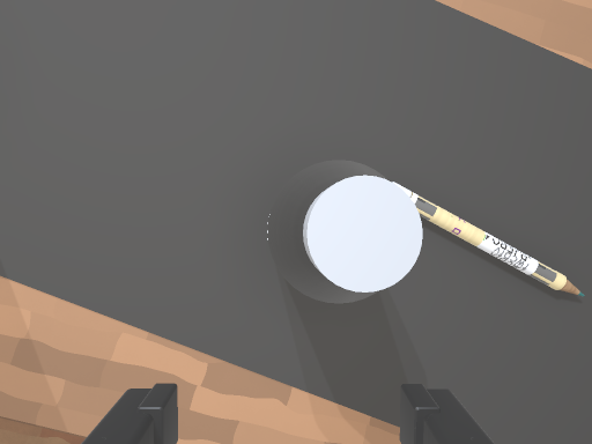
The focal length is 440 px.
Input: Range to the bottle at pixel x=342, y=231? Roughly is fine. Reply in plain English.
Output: Approximately 4 inches.
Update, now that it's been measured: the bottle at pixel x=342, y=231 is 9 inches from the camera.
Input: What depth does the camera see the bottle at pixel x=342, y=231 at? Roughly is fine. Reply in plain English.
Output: You said it's 9 inches.
